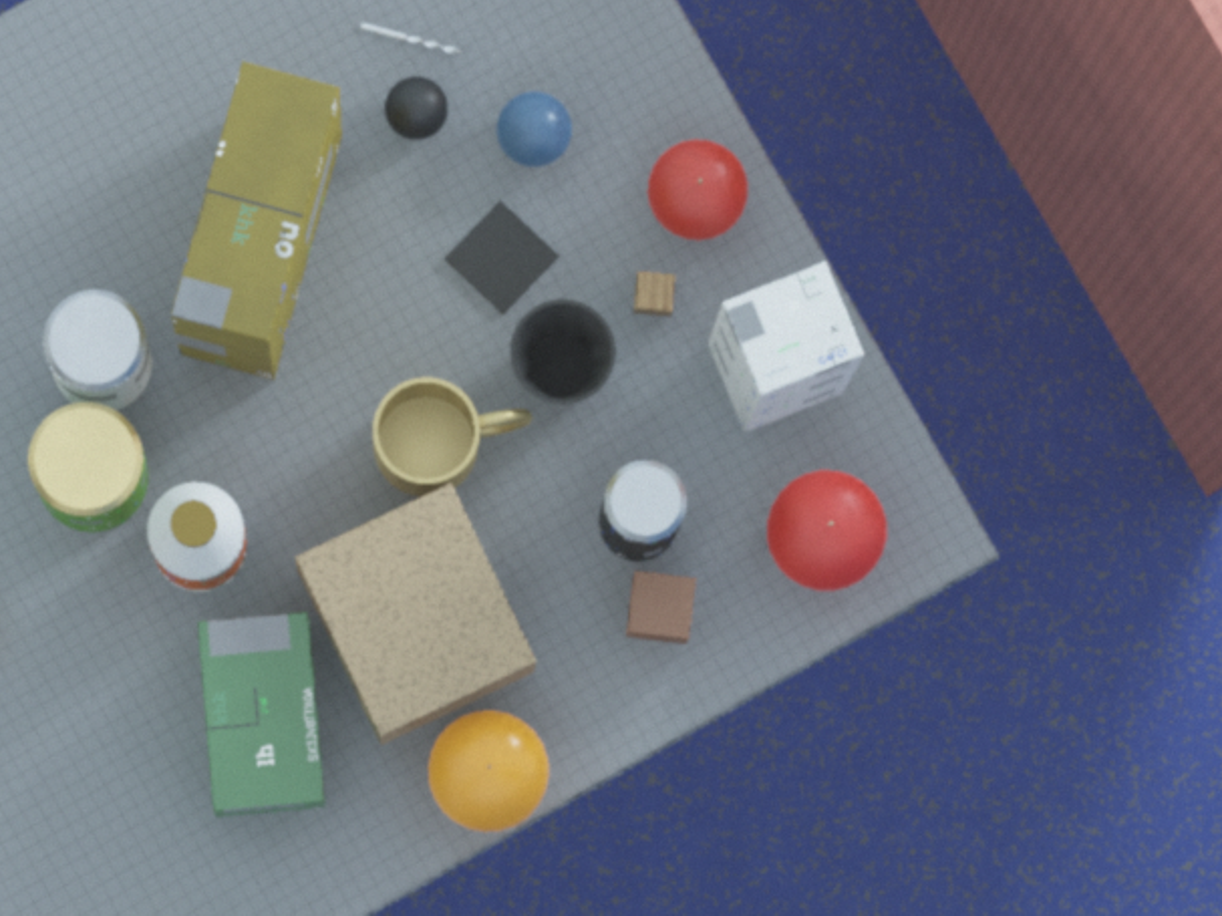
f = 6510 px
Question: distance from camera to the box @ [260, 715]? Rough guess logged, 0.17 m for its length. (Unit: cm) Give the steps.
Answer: Actual span ≈ 12.7 cm
Edge pixels: (252, 616), (269, 811)
Apparent span = √((269 − 252)² + (811 − 616)²) = 196 px
Depth = focal length × actual span / apparent span = 6510 × 12.7 / 196 = 421.8 cm
